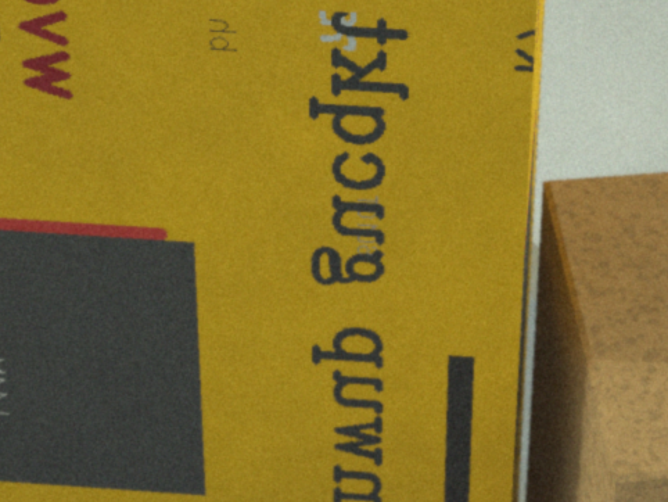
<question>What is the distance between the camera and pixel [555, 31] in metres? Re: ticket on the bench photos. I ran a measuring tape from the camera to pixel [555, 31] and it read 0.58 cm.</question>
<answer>About 0.577 m, going by the photo. Is 0.58 cm a typo?</answer>
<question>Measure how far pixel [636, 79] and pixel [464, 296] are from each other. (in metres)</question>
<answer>0.181 m.</answer>
